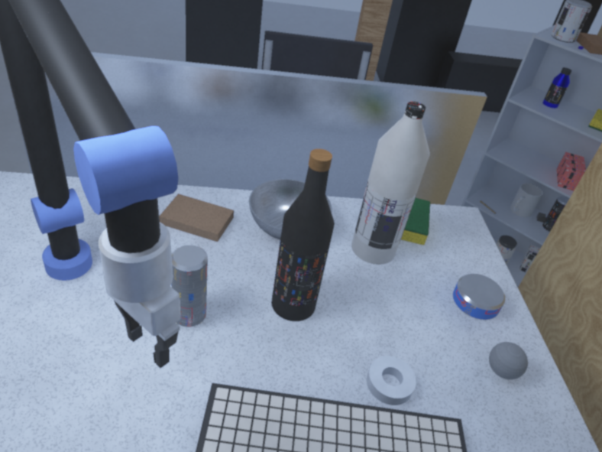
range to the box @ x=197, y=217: 98 cm
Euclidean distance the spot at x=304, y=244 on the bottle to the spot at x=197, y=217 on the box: 31.7 cm
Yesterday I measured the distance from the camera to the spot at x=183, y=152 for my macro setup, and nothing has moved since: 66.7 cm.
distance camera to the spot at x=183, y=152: 66.7 cm
